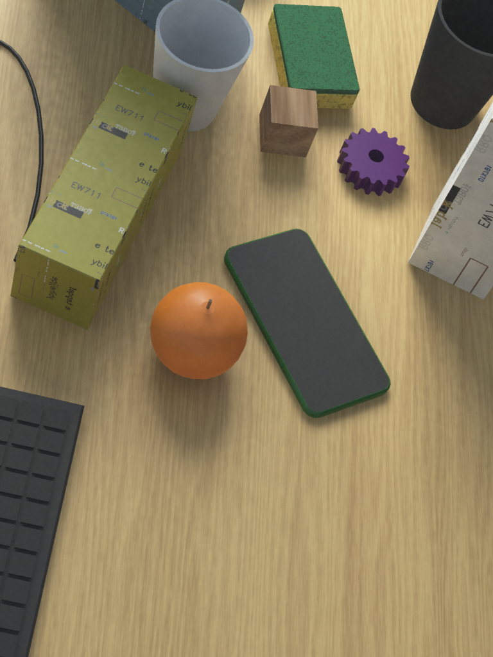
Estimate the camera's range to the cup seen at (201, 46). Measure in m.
Somewhere near 1.212 metres.
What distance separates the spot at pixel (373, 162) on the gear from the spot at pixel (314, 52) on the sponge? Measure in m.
My estimate is 0.116 metres.
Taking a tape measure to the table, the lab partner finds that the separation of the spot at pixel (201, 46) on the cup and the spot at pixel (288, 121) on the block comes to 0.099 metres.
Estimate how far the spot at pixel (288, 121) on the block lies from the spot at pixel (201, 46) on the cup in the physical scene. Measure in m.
You said it's 0.099 metres.
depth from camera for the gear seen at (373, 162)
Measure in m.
It's 1.227 metres away.
